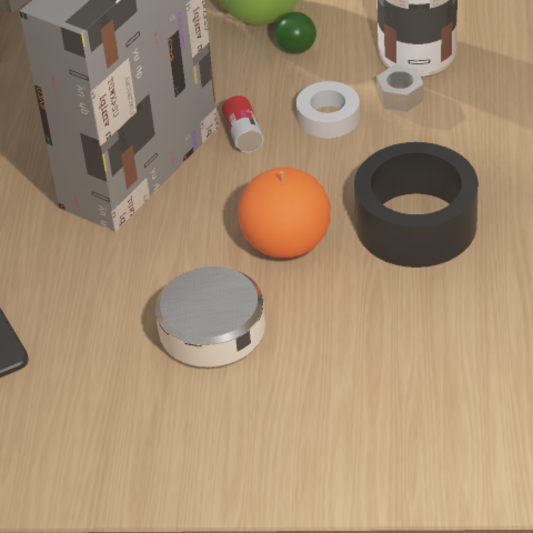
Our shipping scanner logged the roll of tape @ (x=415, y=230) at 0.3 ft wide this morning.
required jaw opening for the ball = 0.1 ft
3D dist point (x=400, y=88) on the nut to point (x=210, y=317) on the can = 1.1 ft
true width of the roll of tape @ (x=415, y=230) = 0.3 ft
